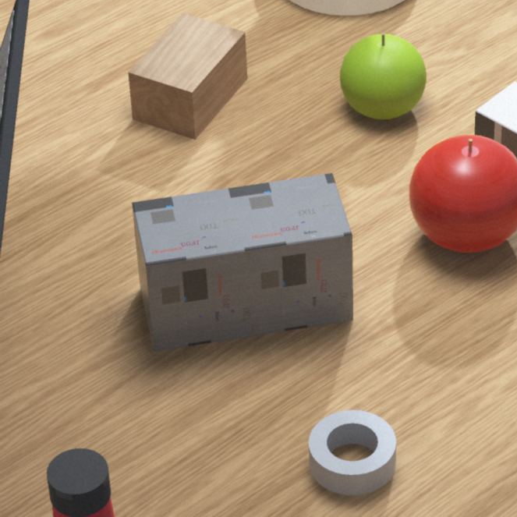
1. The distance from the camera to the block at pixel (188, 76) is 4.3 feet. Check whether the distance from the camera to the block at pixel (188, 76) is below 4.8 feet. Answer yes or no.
Yes
